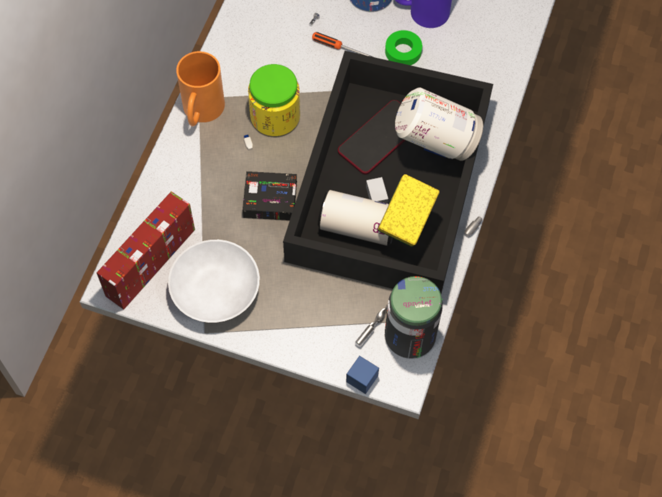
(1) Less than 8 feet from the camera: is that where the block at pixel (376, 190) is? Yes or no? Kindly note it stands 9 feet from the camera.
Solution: No.
